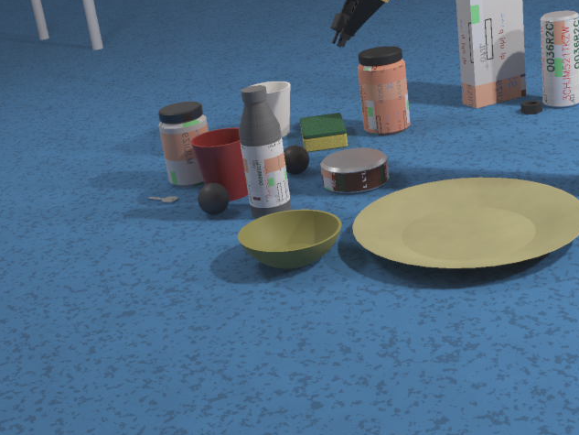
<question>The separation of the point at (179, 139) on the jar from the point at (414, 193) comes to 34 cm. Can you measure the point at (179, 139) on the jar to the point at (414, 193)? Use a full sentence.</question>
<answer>Going straight from the point at (179, 139) on the jar to the point at (414, 193) covers 34 cm.</answer>
